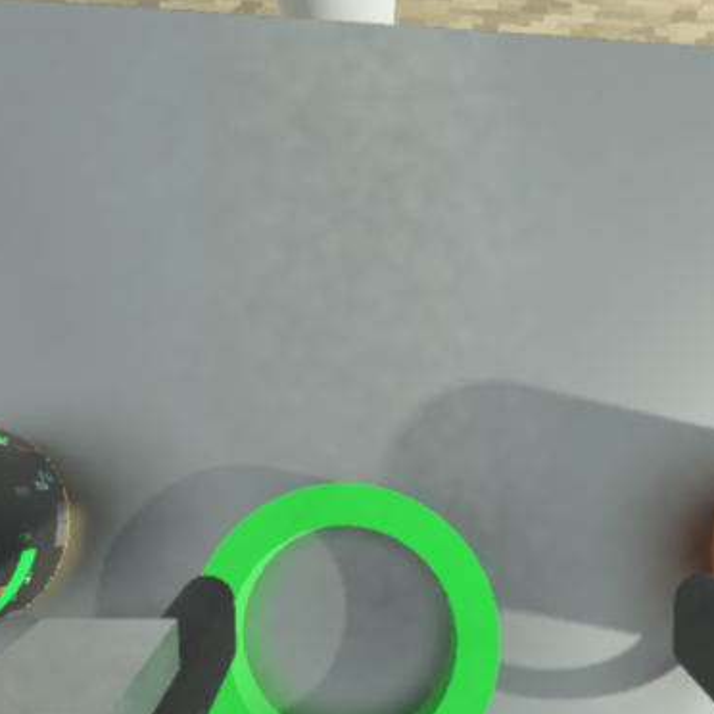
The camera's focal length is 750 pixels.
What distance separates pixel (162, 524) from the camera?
10.8 inches

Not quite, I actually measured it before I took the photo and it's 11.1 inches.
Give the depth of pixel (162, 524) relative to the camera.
11.1 inches

